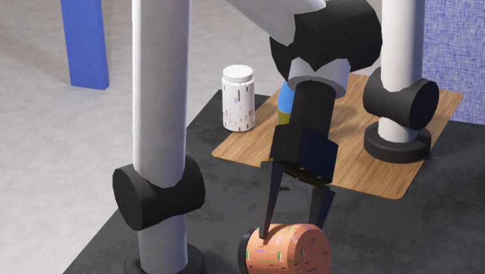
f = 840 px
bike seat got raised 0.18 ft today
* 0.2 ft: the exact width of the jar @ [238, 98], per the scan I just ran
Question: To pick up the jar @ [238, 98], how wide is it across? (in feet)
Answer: 0.2

